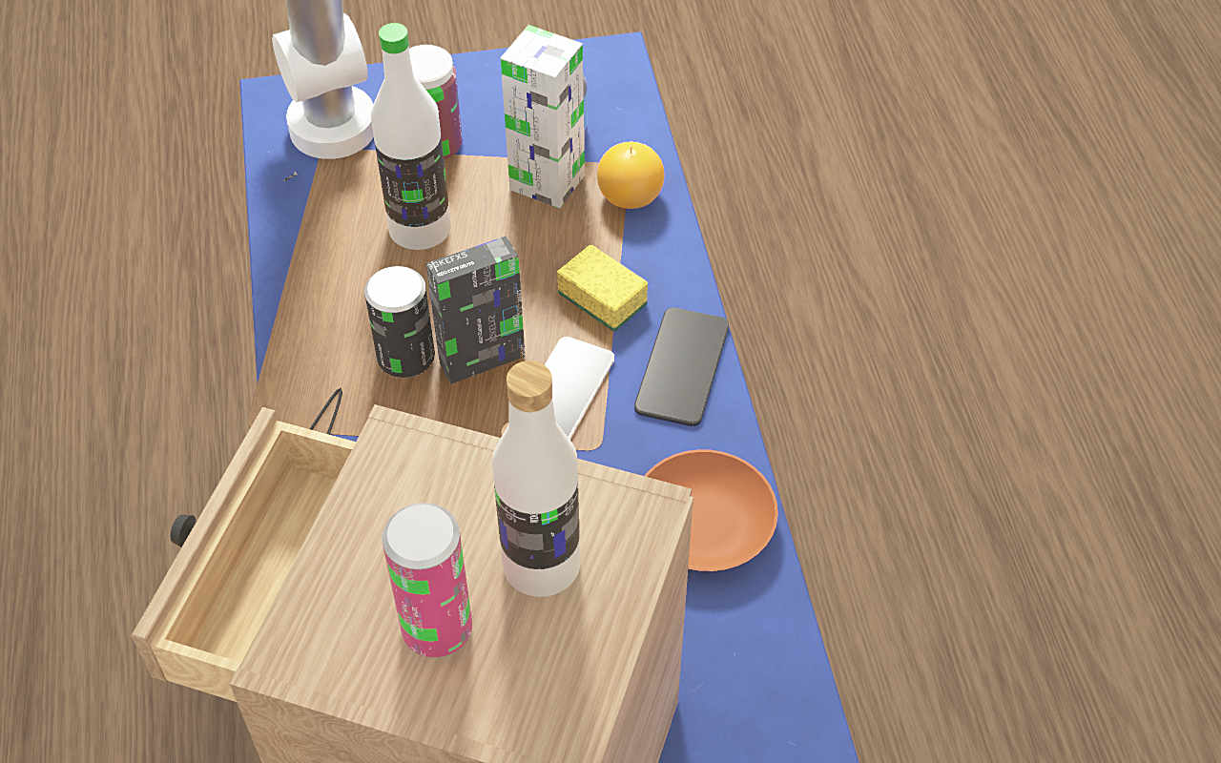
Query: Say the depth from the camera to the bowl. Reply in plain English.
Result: The camera is 166.9 cm from the bowl.
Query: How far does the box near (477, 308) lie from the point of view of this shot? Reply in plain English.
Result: The depth is 169.6 cm.
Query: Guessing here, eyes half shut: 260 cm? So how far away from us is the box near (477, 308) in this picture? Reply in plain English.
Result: Its depth is about 169.6 cm.
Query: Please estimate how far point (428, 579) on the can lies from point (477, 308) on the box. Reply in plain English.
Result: I get 65.9 cm.
